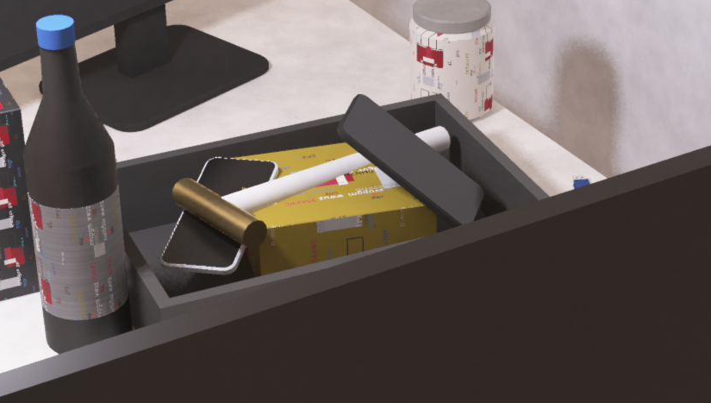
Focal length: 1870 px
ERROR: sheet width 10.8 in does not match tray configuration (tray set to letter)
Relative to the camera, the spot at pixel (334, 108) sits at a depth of 79.9 in.
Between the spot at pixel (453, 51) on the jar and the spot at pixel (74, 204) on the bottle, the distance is 21.2 in.
